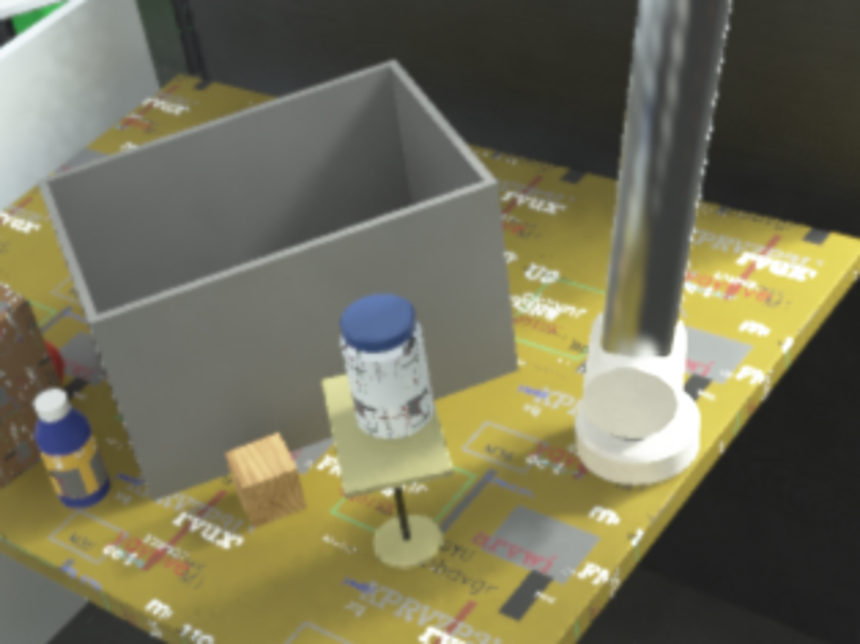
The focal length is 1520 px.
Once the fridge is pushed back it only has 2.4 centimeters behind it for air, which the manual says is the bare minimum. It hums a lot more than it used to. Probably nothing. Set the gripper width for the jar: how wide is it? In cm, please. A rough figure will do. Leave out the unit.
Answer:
6
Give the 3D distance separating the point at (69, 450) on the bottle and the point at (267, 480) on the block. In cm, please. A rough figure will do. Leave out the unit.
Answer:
19
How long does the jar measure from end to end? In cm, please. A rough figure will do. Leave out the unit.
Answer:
12
